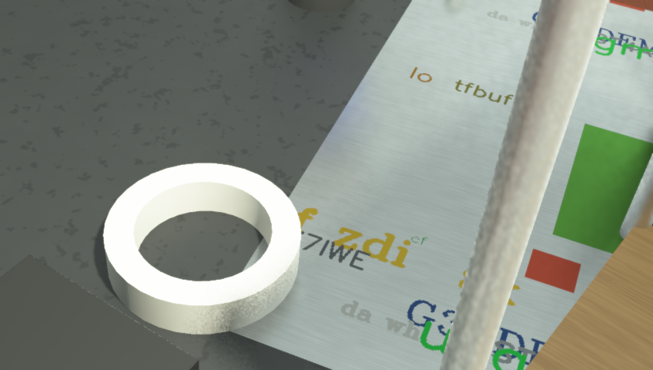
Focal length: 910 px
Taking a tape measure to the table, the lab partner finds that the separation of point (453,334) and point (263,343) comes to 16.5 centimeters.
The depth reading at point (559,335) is 42.9 centimeters.
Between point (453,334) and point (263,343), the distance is 16.5 centimeters.
